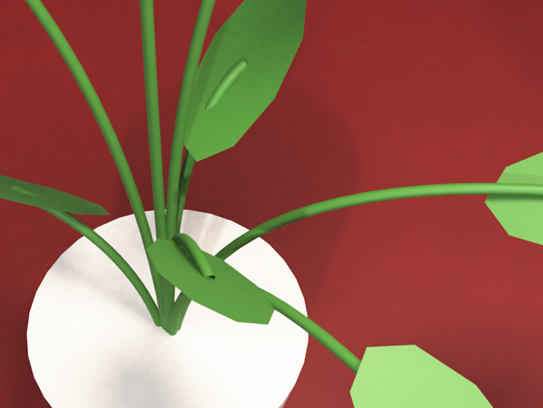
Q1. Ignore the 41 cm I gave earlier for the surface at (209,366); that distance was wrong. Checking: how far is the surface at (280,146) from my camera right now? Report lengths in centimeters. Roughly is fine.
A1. ~74 cm

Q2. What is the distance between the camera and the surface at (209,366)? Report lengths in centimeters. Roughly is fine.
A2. ~55 cm

